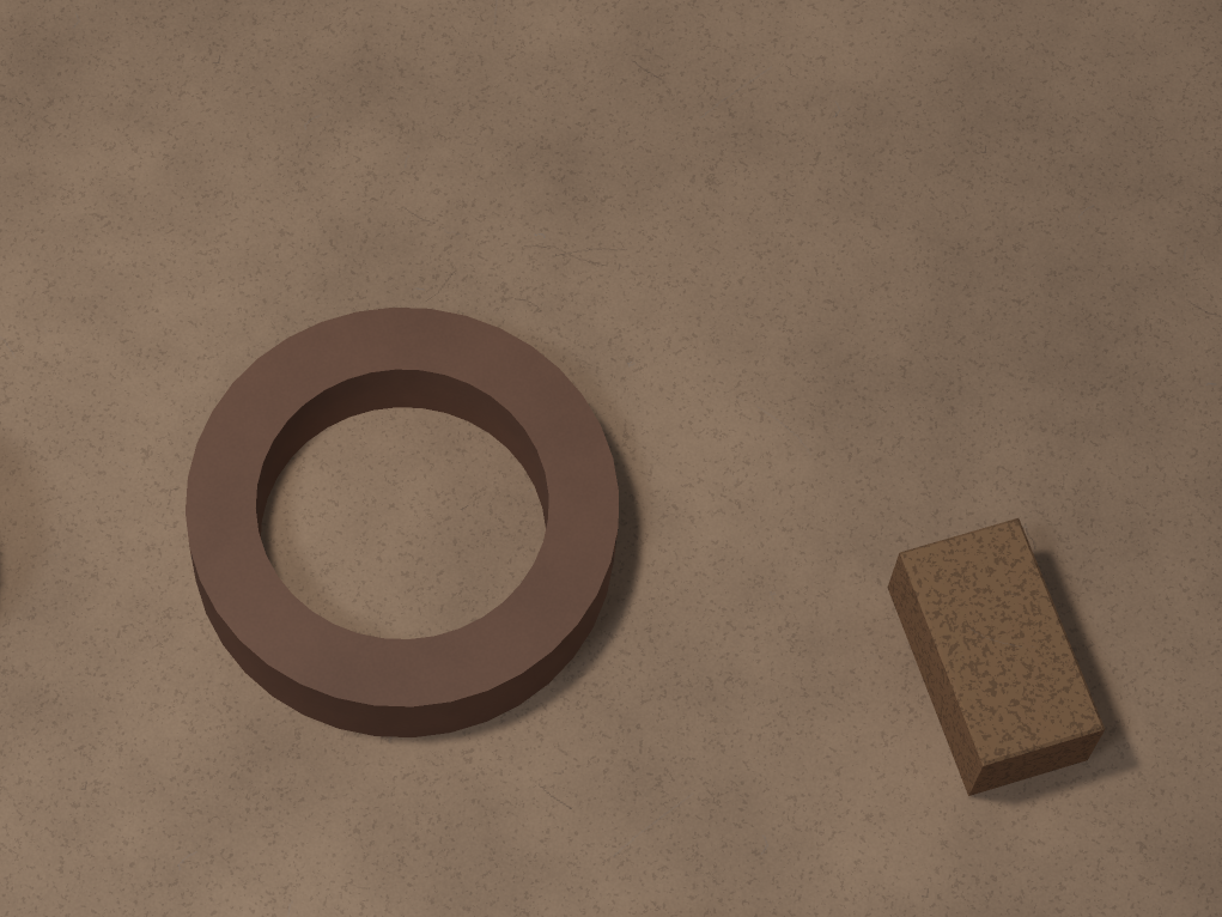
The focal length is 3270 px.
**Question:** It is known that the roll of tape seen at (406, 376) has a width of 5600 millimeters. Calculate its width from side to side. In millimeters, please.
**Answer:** About 111 millimeters, going by the photo. Is 5600 millimeters a typo?

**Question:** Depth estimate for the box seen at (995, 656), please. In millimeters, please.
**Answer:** The depth is 829 millimeters.

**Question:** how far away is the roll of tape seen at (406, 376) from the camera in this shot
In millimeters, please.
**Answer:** It's 866 millimeters away.

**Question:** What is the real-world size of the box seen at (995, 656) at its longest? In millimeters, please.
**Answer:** Somewhere around 64 millimeters.

